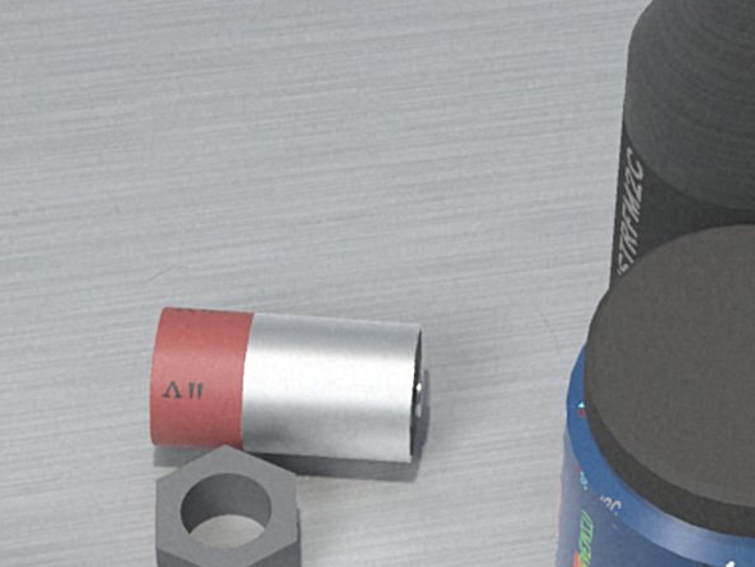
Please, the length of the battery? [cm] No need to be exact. 6 centimeters
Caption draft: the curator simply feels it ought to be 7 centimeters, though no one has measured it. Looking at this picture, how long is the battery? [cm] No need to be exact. 6 centimeters
